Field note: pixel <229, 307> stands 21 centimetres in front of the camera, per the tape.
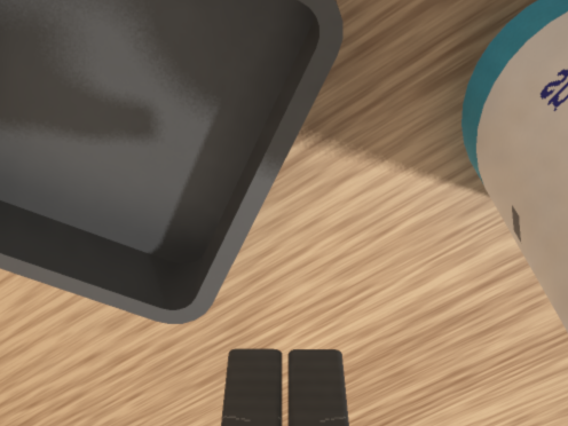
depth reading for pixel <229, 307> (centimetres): 21
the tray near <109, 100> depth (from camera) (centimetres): 16.9
